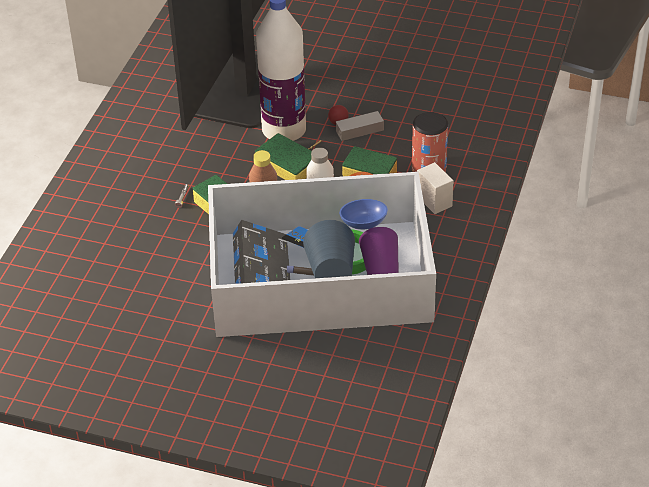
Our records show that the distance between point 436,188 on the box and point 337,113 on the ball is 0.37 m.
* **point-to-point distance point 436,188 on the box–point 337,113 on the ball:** 0.37 m.
